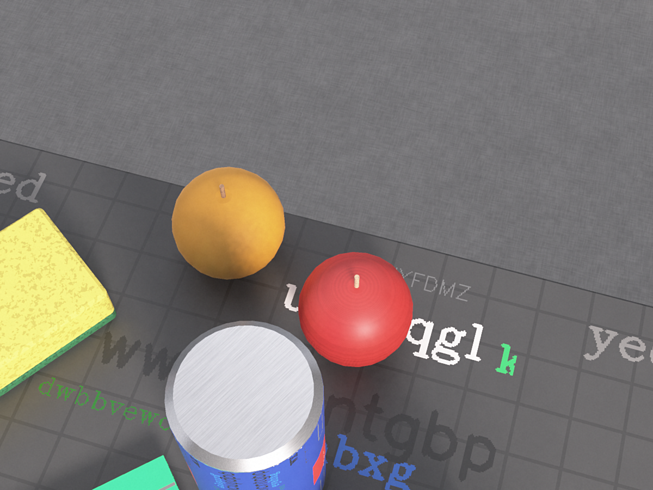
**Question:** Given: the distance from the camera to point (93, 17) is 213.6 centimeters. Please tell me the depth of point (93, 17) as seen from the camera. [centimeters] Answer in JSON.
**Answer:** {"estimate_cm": 213.6}

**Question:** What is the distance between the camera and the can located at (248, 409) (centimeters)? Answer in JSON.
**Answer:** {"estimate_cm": 51.1}

